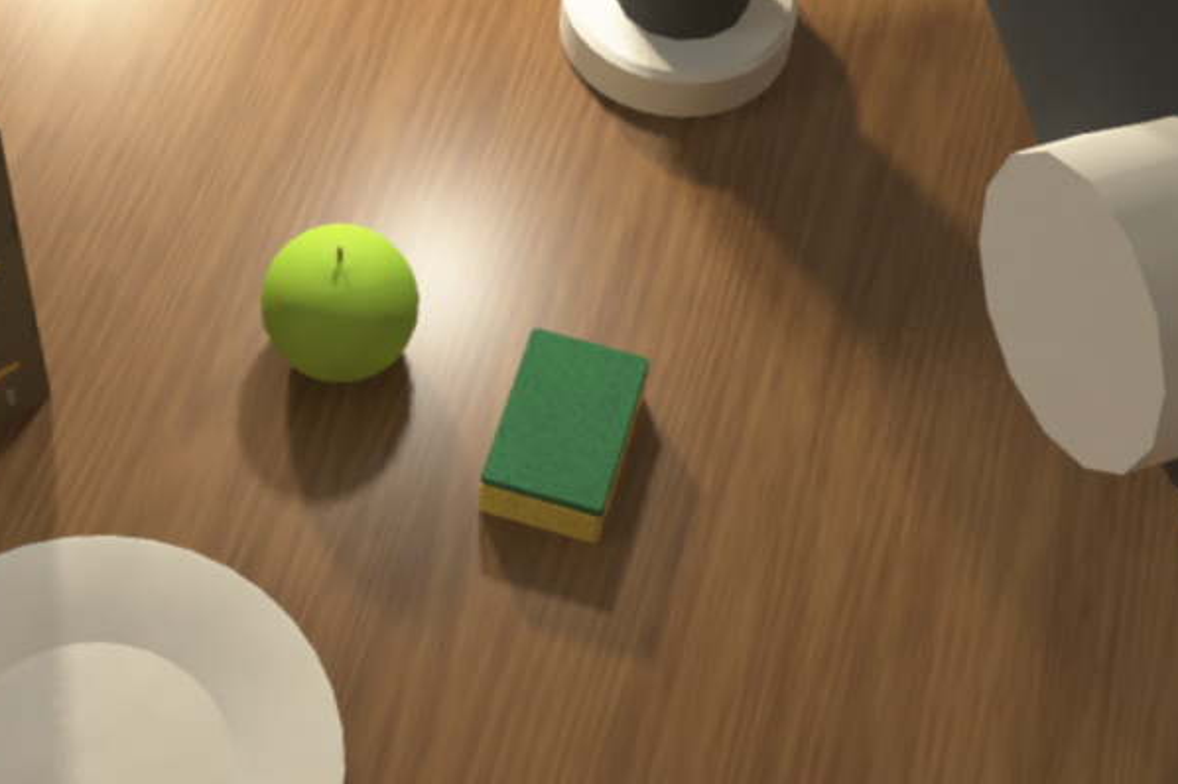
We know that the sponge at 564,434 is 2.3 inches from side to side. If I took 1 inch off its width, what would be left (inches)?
1.3 inches
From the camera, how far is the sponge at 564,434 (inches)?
roughly 42.2 inches
